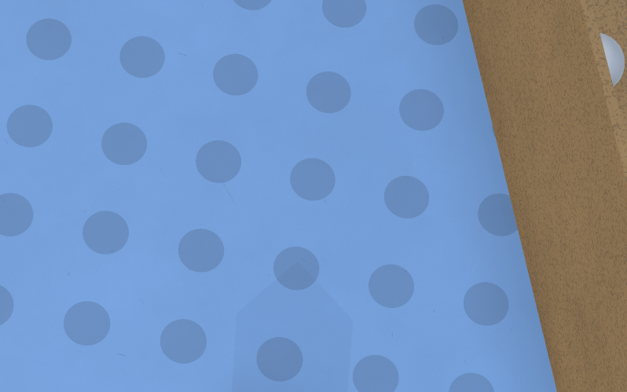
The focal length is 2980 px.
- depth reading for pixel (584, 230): 1.29 meters
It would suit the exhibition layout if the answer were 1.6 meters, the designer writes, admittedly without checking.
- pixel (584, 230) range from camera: 1.29 meters
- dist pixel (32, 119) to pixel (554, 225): 0.26 meters
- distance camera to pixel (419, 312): 1.41 meters
